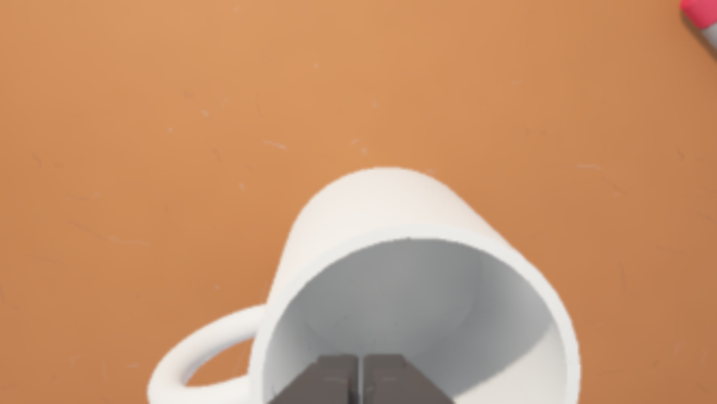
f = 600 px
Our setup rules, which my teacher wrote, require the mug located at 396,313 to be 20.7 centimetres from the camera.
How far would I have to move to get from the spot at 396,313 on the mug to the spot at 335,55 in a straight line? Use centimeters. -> 9.9
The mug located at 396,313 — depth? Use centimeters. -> 23
